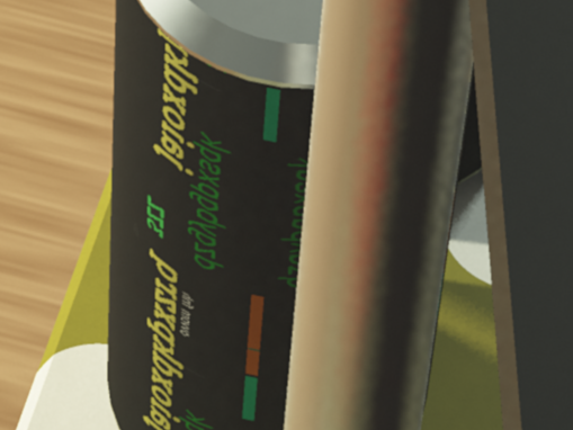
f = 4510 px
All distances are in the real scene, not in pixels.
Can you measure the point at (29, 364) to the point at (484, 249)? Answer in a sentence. That's roughly 73.5 cm.
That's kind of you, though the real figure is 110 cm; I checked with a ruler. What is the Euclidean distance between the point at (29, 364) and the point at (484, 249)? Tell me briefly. From what you told me, 110 cm.
